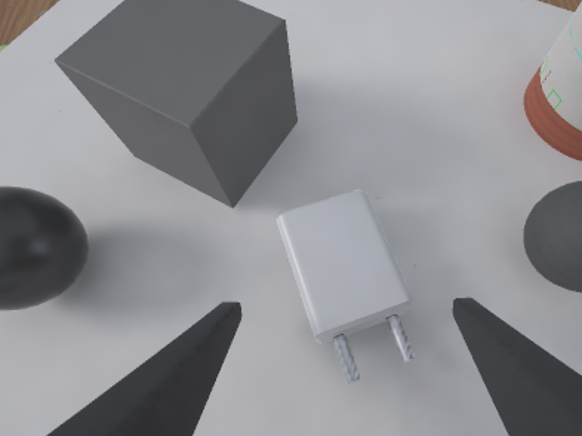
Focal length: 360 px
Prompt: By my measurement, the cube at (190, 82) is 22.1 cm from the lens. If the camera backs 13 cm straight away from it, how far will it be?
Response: It works out to 35.1 cm.

